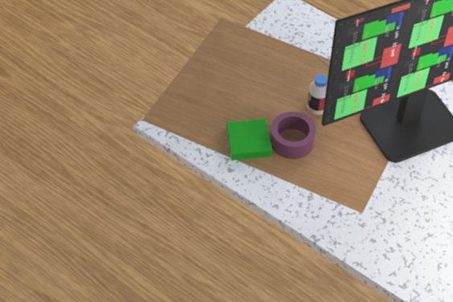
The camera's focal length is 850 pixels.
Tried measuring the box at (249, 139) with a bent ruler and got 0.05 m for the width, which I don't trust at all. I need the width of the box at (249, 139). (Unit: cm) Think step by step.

Distance from the camera ~ 200.2 cm
Edge pixels: (229, 141), (269, 137)
Apparent size = sqrt((269 - 229)**2 + (141 - 137)**2) = 40 px
True size = distance from the camera * apparent size / focal length = 200.2 * 40 / 850 = 9.4 cm
